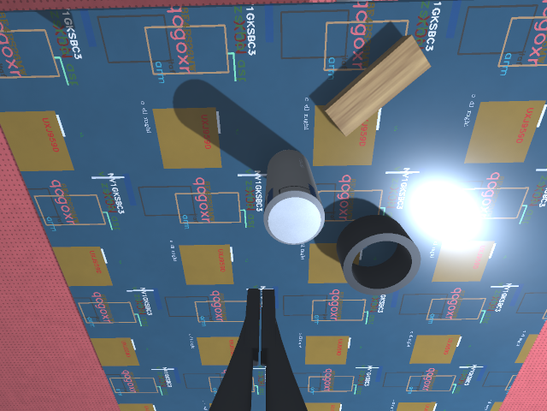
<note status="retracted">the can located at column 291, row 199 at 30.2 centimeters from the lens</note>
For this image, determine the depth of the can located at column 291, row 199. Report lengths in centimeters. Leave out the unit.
24.3
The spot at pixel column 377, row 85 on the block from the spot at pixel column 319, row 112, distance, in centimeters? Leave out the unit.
6.7
